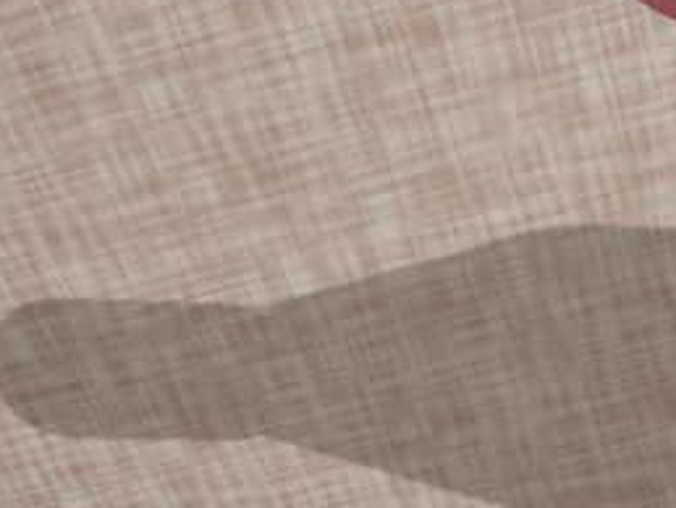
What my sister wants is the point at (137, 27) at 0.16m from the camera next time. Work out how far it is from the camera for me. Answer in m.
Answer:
Roughly 0.248 meters.
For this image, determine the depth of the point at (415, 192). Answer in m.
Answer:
I'd say 0.257 meters.
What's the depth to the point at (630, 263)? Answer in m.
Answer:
0.26 meters, roughly.
